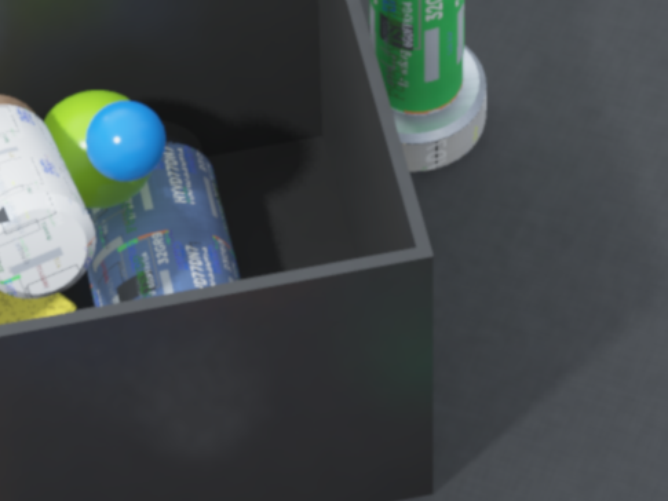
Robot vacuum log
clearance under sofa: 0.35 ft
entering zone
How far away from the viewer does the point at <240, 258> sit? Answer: about 7.8 ft
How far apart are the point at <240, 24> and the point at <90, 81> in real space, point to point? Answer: about 0.3 ft
